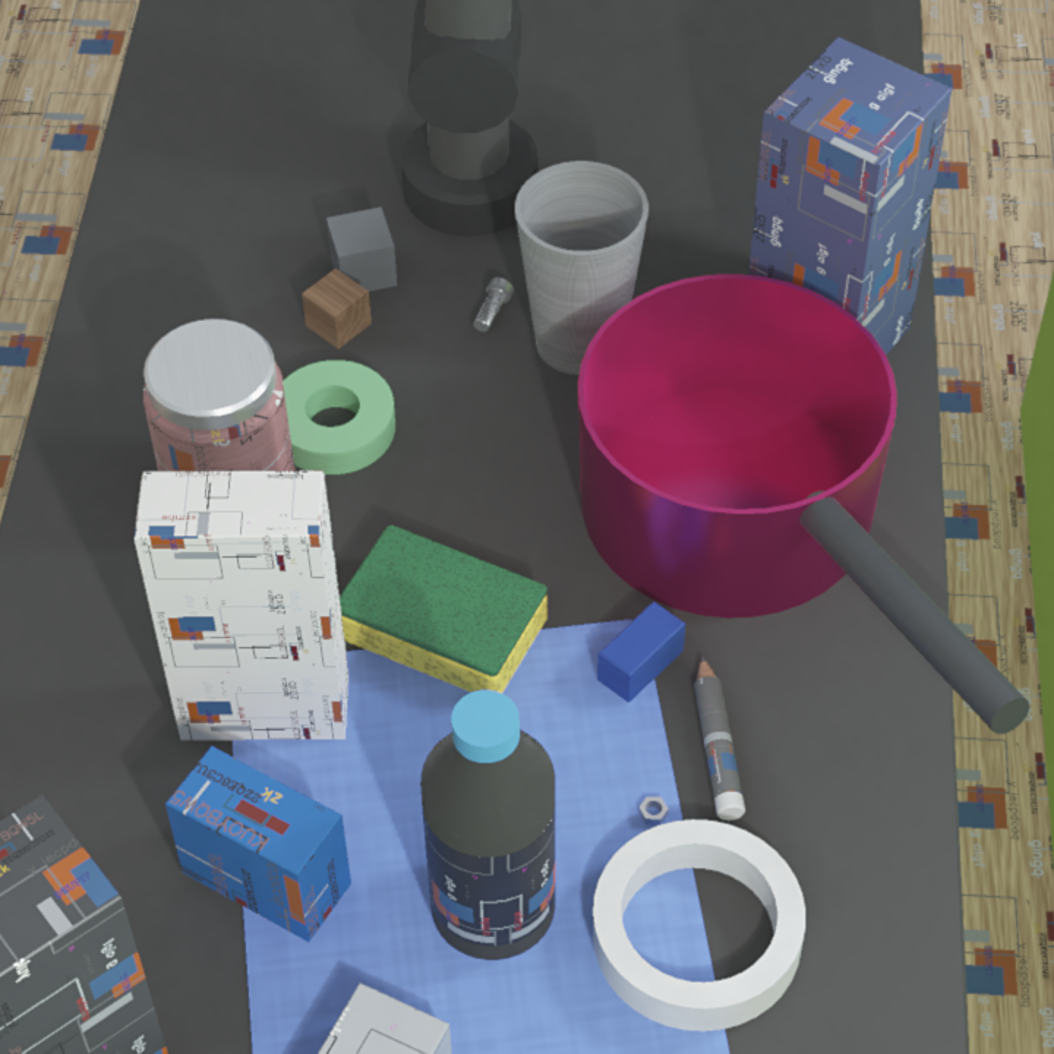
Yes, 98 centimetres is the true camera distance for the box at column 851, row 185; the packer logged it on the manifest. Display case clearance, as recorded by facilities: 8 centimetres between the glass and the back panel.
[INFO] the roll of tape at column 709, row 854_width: 8 centimetres.
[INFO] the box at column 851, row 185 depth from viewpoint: 98 centimetres.
